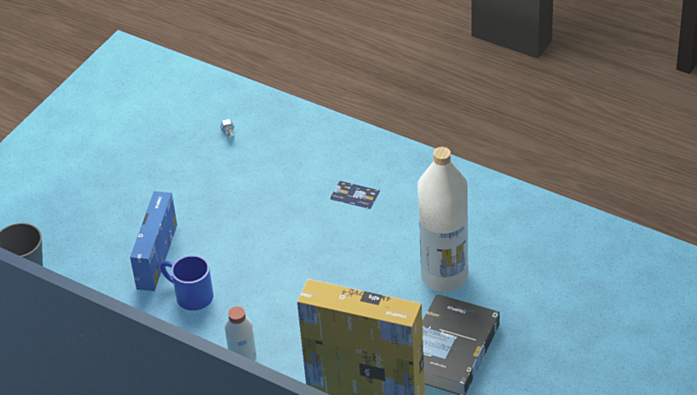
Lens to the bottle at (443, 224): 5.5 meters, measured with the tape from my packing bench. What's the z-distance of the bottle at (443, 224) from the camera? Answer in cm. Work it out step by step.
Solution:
Depth ≈ 550.0 cm (from the question)
No estimate is needed, so the answer is 550.0 cm.
